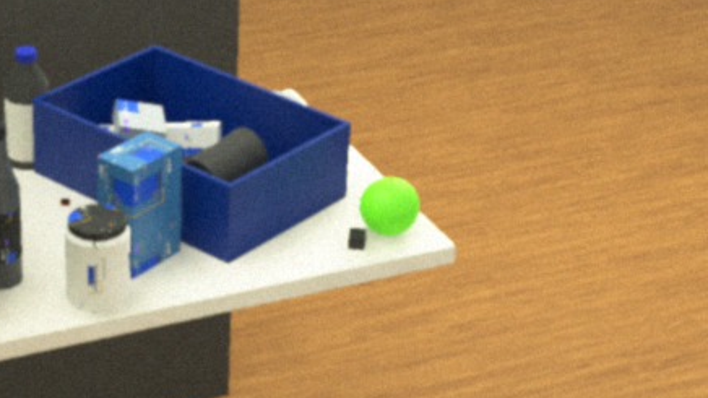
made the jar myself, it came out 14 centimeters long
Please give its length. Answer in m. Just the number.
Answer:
0.14
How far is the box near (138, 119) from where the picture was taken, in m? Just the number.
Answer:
2.8
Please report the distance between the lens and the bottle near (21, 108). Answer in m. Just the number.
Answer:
2.83
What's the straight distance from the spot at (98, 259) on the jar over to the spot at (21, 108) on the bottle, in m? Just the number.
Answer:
0.41
